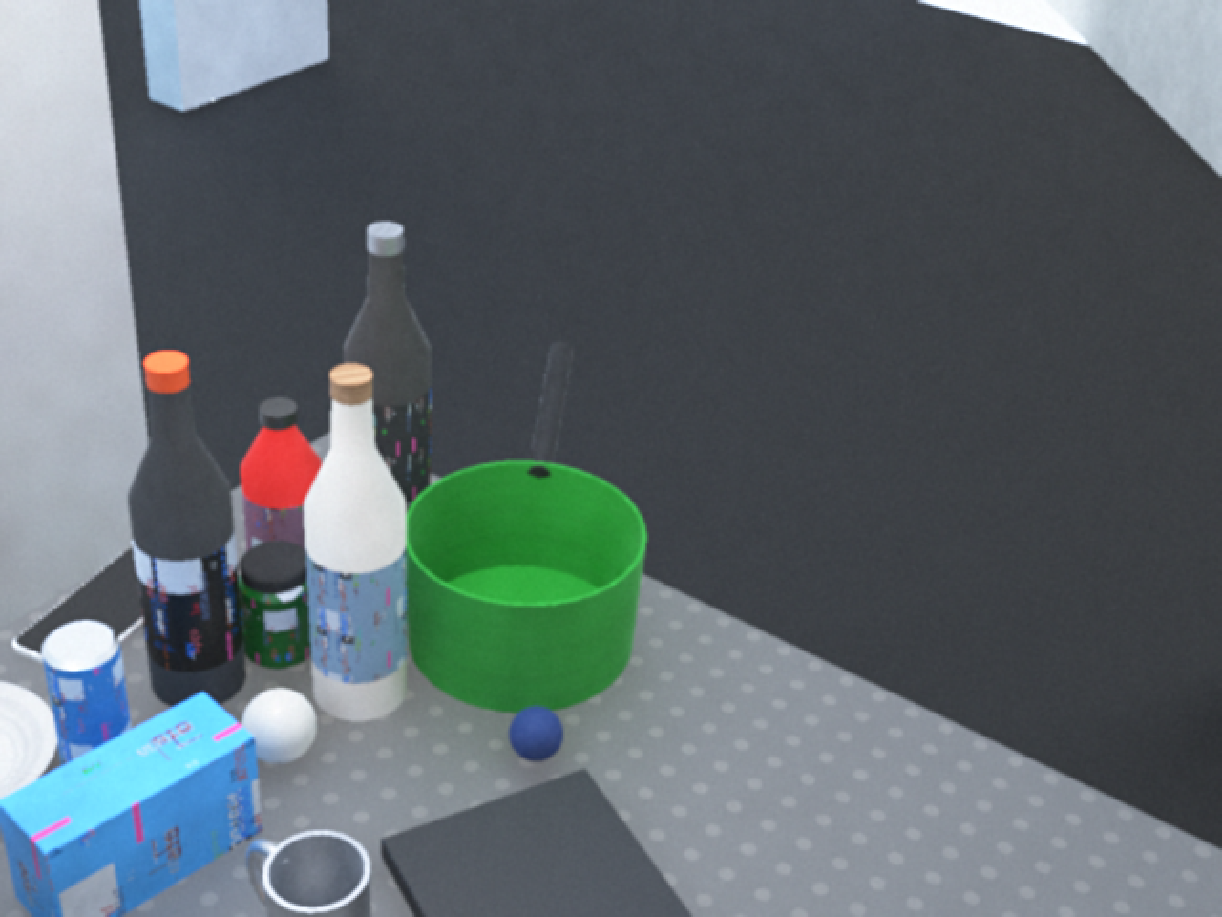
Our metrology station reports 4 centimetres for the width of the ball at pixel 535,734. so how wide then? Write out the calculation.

Actual size ≈ 4.0 cm (from the question)
Answer: 4.0 cm
